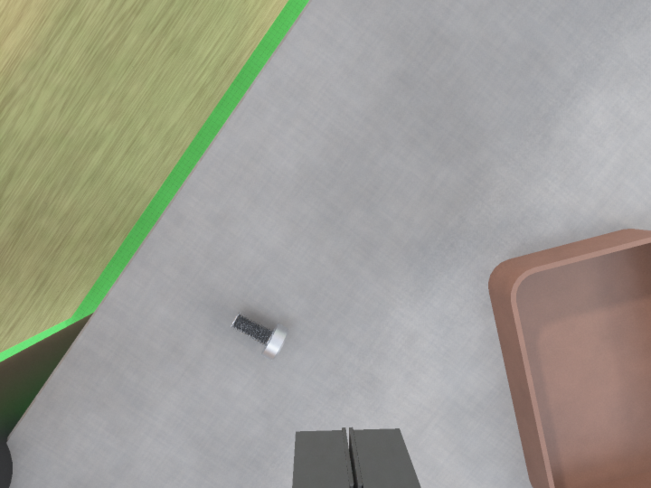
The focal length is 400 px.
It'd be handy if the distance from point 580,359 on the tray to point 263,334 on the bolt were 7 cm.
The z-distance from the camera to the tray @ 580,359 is 27.9 cm.
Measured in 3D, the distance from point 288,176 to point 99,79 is 35.6 cm.
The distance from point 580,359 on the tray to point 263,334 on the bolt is 21.7 cm.
